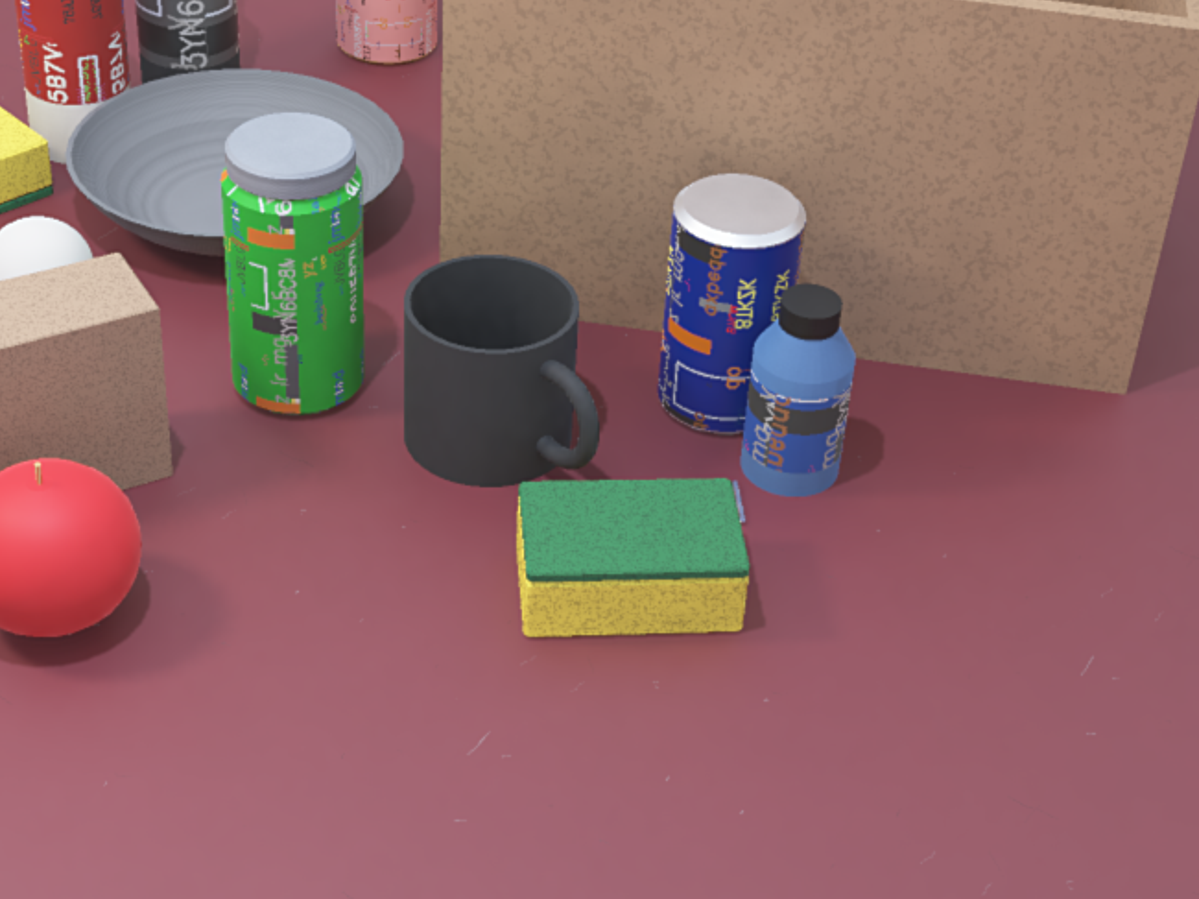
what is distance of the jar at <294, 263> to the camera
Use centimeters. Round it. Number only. 102
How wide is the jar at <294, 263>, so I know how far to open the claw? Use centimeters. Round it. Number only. 7
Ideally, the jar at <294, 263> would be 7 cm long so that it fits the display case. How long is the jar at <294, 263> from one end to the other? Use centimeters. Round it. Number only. 15
